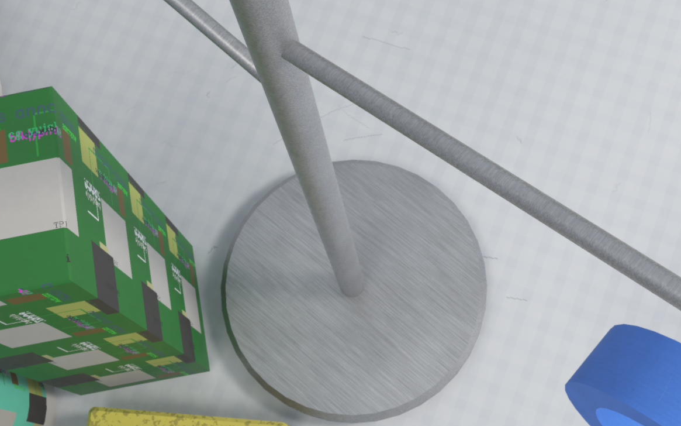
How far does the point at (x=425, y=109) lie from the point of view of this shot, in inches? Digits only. 22.1
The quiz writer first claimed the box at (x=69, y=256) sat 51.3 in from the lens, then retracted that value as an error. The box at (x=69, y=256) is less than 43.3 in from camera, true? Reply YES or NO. YES
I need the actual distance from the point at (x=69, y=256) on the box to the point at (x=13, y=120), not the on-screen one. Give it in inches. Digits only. 2
